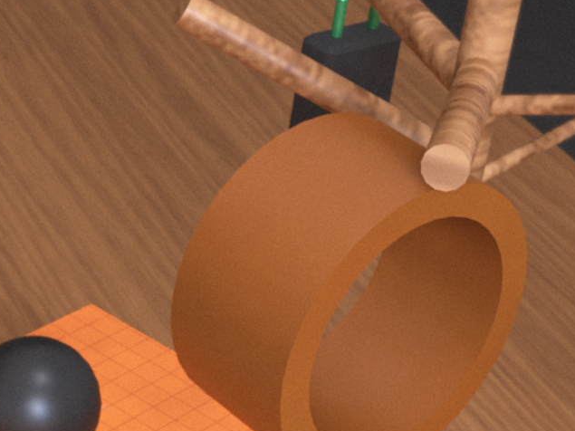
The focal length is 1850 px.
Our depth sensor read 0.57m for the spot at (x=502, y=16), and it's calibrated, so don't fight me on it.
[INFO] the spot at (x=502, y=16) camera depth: 0.57m
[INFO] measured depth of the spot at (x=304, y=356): 0.494m
